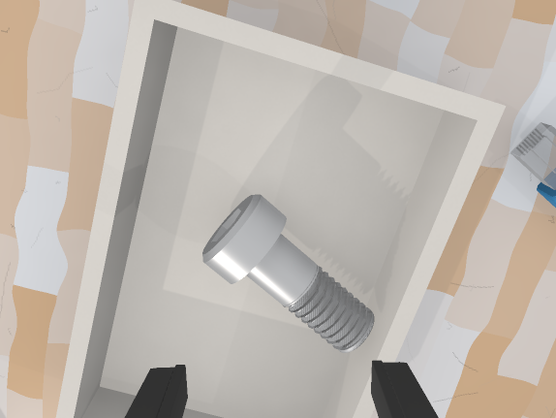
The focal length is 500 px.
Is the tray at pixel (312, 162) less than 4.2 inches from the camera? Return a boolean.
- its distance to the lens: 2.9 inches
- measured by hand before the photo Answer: true
